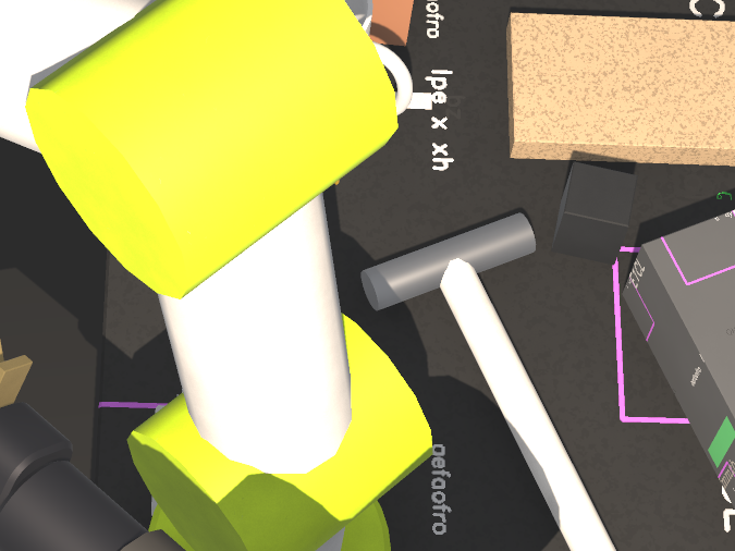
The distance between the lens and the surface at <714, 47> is 5.2ft.
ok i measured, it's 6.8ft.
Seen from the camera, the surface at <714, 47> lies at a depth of 6.8ft.
